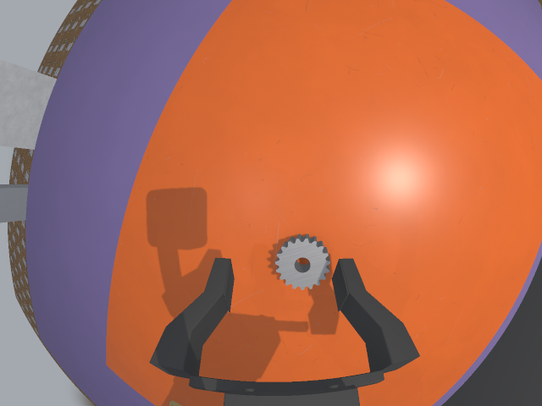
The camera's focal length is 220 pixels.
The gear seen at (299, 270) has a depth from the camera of 14.9 cm.
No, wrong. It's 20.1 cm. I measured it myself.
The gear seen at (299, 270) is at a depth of 20.1 cm.
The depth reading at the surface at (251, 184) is 22.6 cm.
